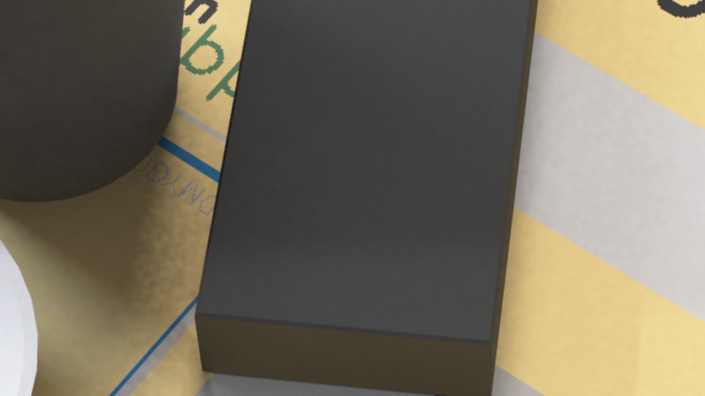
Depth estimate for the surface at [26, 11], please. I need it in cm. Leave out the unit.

63

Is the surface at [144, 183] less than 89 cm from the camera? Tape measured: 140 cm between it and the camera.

No.

